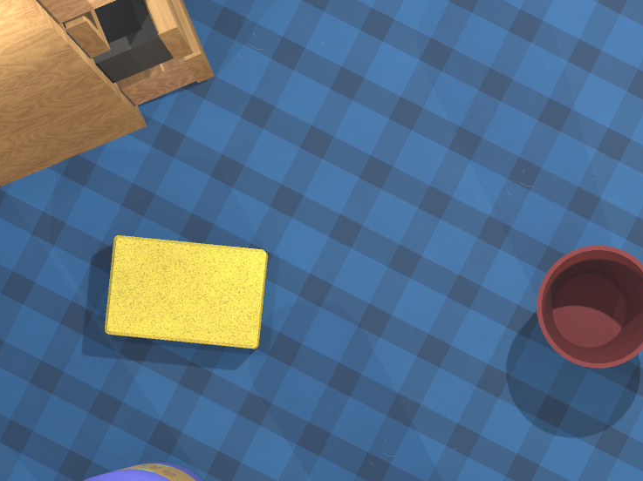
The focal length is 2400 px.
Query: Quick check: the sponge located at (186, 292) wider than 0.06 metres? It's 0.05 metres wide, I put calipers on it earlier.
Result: nope
